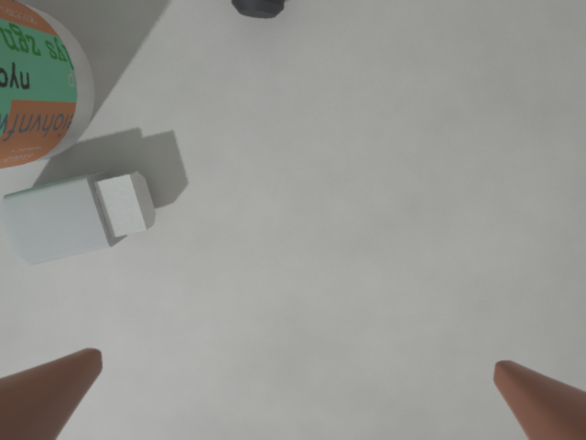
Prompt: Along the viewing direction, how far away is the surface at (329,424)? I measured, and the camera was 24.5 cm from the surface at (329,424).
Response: 24.5 cm.

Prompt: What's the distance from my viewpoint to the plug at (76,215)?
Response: Approx. 19.9 cm.

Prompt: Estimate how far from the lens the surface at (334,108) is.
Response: Approx. 20.8 cm.

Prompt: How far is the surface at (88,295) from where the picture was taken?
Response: Approx. 23.1 cm.

